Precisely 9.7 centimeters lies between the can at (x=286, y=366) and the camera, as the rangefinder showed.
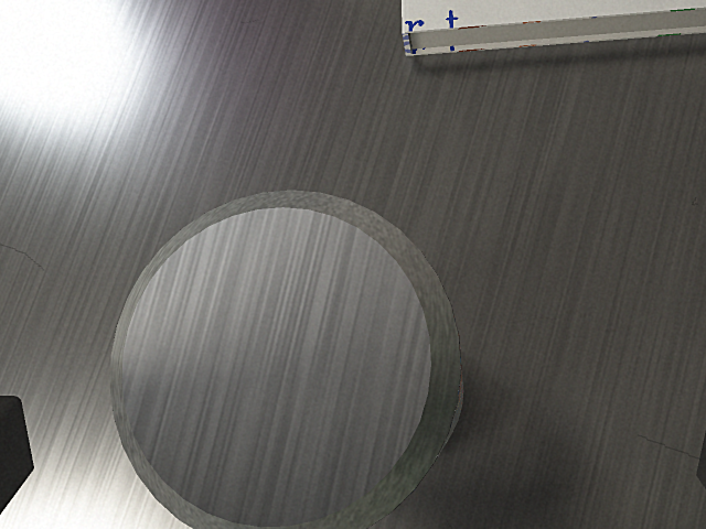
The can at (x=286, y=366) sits 9.7 centimeters from the camera.
